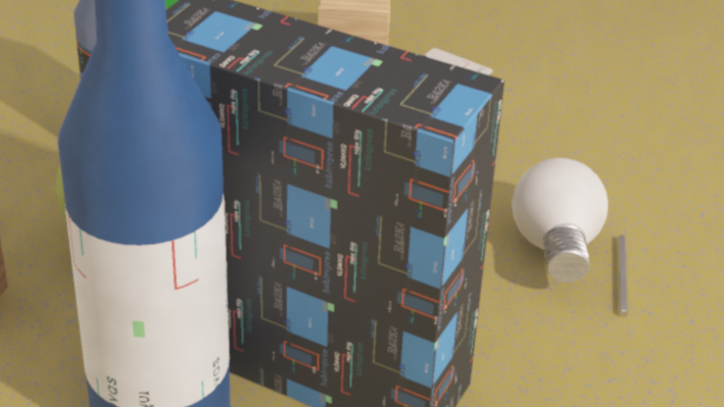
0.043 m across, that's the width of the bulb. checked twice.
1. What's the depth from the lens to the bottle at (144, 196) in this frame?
0.481 m
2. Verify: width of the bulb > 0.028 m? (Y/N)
Y
